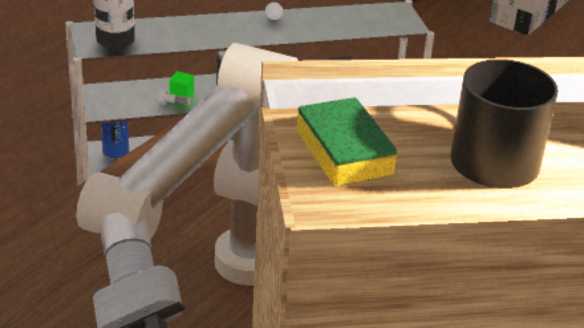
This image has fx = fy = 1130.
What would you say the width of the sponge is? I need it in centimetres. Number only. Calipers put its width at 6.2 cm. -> 6.2
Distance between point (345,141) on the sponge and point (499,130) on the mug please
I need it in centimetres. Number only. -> 12.8
